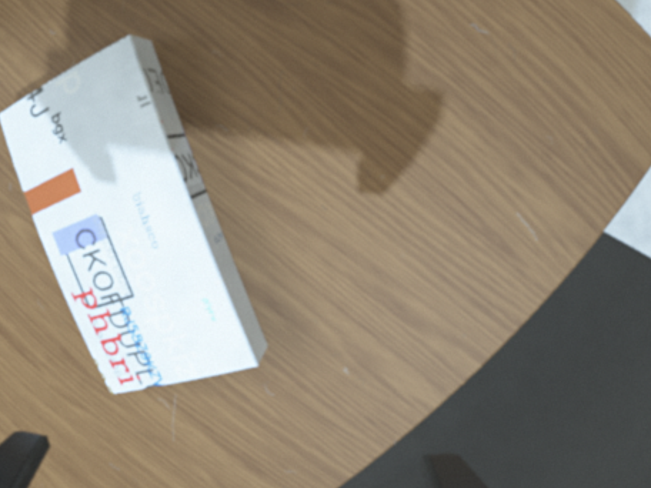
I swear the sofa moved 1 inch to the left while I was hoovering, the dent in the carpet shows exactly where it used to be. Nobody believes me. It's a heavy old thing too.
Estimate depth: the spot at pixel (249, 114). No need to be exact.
8 inches

